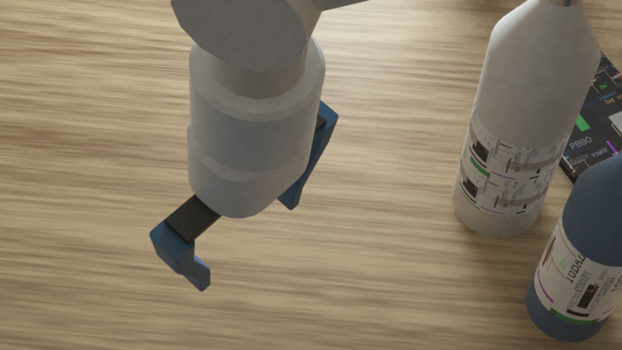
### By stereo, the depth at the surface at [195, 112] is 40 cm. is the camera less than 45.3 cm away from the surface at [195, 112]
Yes.

